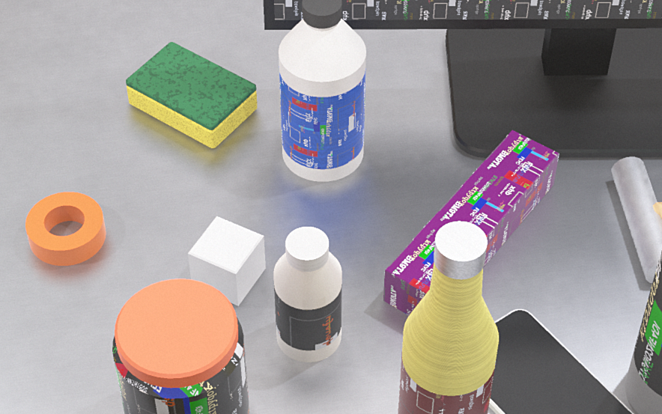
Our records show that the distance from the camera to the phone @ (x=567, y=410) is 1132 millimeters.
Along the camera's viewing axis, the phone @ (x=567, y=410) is 1132 millimeters out.
